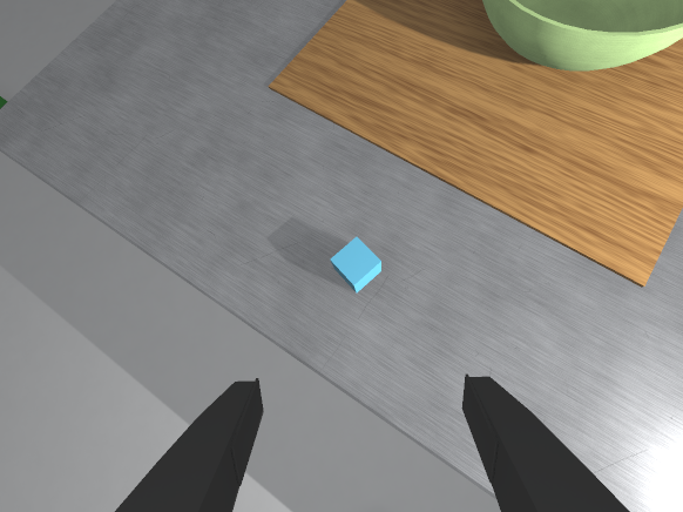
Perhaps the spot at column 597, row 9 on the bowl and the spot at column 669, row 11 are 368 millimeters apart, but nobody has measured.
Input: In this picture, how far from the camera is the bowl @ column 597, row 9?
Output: It's about 286 millimeters away.
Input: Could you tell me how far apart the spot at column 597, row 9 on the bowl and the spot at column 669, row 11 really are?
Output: I'd say 51 millimeters.
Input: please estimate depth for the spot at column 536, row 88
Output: I'd estimate 274 millimeters.
